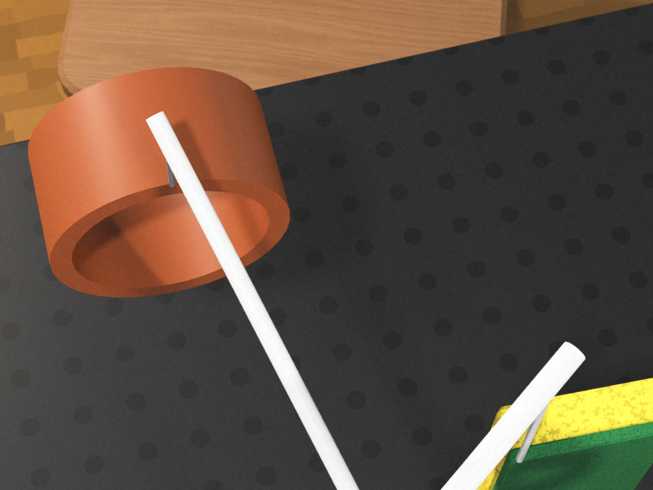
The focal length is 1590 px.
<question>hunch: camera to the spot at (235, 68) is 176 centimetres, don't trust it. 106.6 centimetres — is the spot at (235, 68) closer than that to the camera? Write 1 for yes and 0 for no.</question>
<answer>0</answer>
